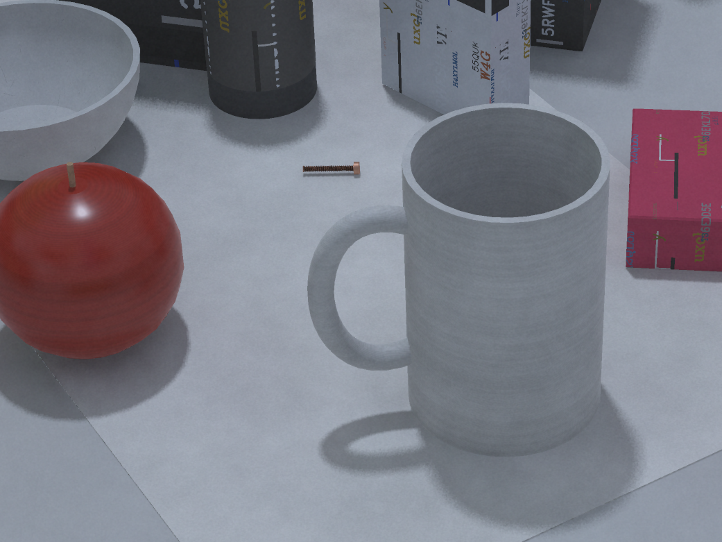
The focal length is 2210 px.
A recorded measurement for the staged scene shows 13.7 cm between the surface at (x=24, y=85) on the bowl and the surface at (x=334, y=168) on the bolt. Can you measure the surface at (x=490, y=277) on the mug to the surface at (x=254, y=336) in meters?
0.127 meters
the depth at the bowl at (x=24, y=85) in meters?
0.892 meters
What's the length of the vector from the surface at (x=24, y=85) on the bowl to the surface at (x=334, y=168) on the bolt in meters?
0.137 meters
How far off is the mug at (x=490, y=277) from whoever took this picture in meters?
0.678 meters
